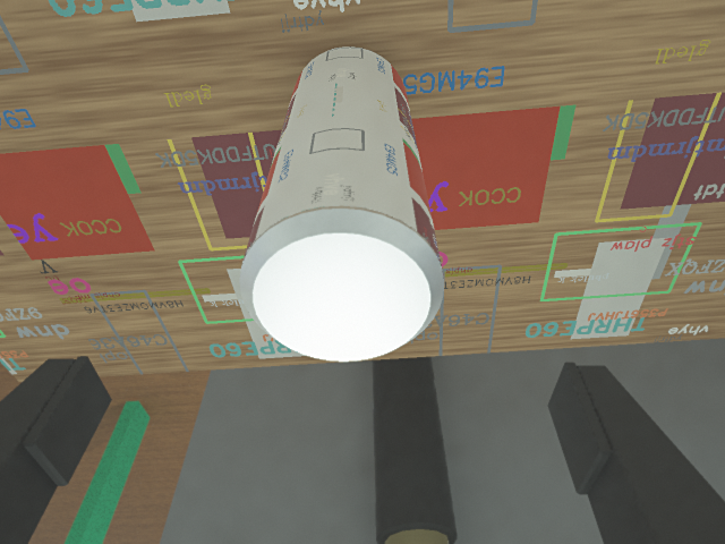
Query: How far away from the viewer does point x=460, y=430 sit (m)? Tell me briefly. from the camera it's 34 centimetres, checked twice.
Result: In camera coordinates, point x=460, y=430 has a depth of 0.34 m.
